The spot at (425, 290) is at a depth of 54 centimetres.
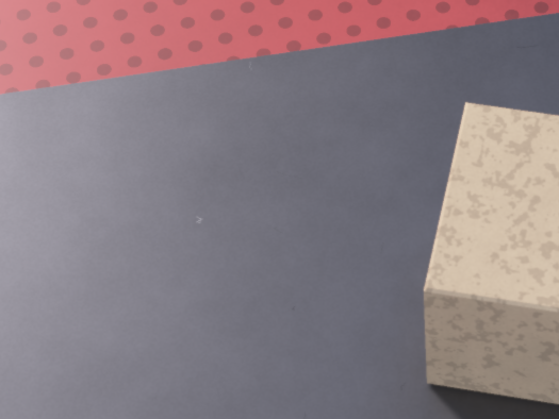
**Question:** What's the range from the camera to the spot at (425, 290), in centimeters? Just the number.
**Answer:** 54

